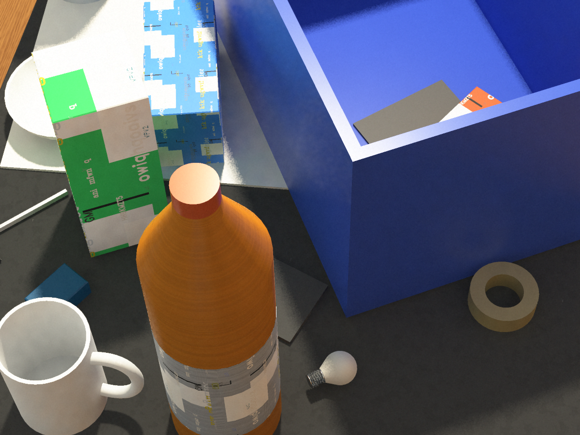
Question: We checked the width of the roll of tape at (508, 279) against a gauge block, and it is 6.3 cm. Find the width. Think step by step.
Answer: Real size = 6.3 cm, as given
Answer: 6.3 cm
